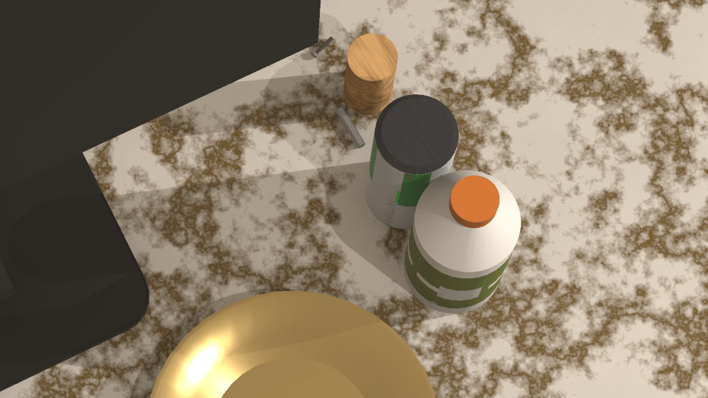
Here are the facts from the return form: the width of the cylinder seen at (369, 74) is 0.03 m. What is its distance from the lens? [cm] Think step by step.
Real span = 3.0 cm (your figure)
Opposite edges: (346, 71), (394, 76)
Span in pixels = sqrt((394 - 346)^2 + (76 - 71)^2) = 48 px
Focal length: about 2100 px
Distance = focal length * real span / span in pixels = 2100 * 3.0 / 48 = 131.2 cm
